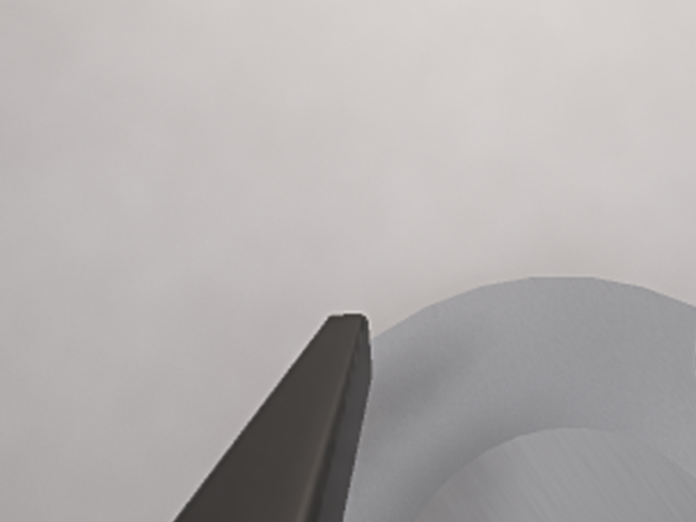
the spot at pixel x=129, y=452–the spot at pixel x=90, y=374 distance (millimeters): 26
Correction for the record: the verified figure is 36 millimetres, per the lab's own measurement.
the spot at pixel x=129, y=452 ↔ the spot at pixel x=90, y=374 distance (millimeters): 36
